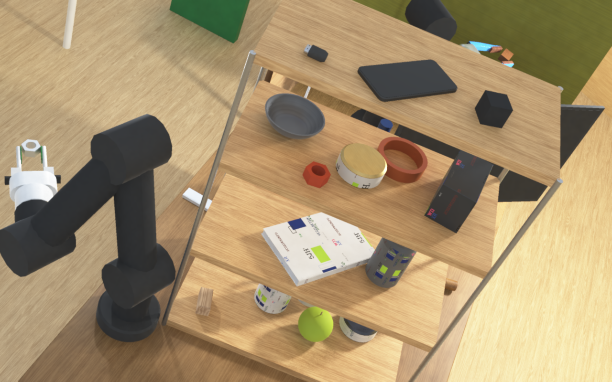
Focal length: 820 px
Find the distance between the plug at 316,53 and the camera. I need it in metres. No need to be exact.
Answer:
about 1.2 m
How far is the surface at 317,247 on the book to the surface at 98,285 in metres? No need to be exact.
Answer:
about 1.1 m
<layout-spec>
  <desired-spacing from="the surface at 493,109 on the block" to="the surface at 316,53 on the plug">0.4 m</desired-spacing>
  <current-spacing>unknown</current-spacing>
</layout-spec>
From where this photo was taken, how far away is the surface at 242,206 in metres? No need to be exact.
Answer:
about 1.6 m
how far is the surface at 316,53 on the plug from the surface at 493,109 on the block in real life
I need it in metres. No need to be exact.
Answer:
about 0.3 m
